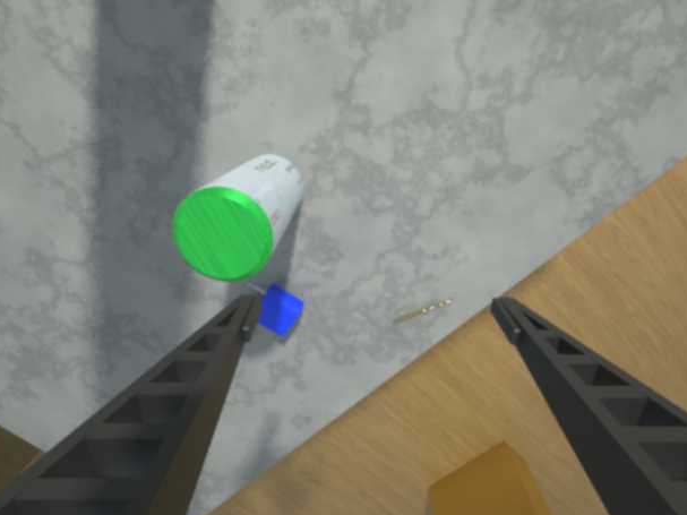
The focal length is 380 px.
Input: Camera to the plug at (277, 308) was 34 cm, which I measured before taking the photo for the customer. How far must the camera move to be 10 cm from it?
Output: That comes to 24 cm.
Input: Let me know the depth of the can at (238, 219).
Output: 19.3 cm from the camera.
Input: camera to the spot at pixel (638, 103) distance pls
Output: It's 28.9 cm away.
